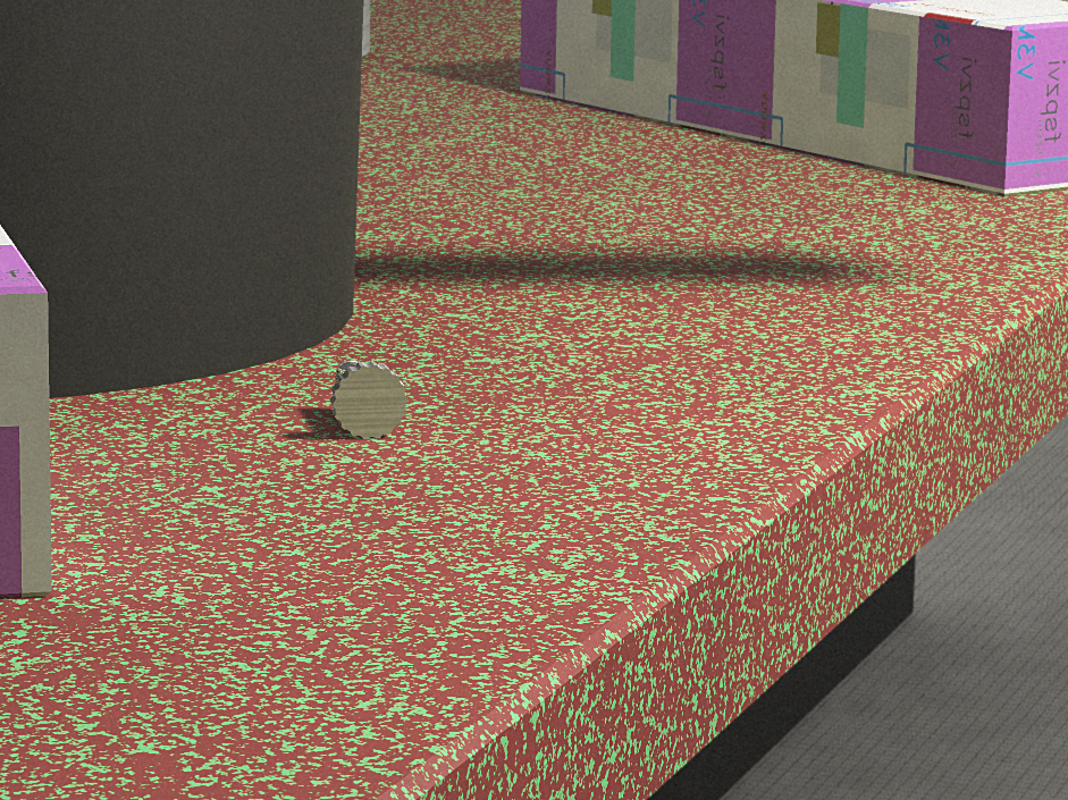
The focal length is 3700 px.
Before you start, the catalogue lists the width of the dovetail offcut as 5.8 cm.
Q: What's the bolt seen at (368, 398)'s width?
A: 1.2 cm
